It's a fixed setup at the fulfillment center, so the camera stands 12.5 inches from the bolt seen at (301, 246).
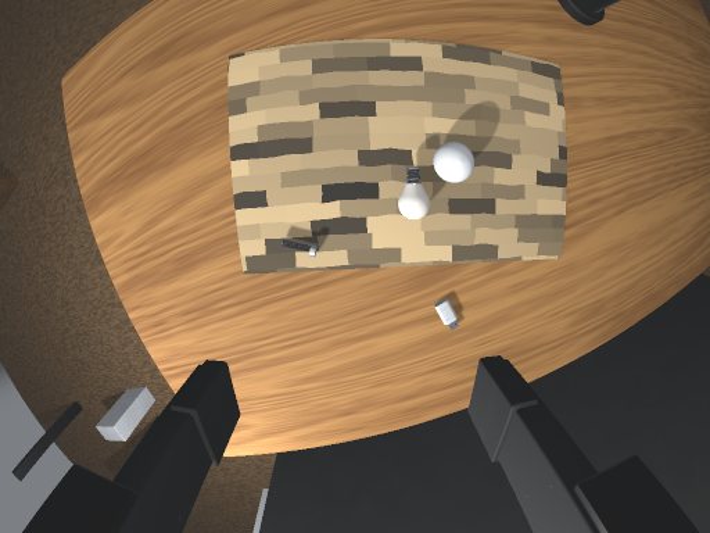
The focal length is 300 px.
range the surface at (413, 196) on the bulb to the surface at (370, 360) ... 8.4 inches
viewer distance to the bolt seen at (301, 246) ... 12.5 inches
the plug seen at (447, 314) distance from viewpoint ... 13.6 inches
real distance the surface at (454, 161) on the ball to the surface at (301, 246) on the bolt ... 7.1 inches
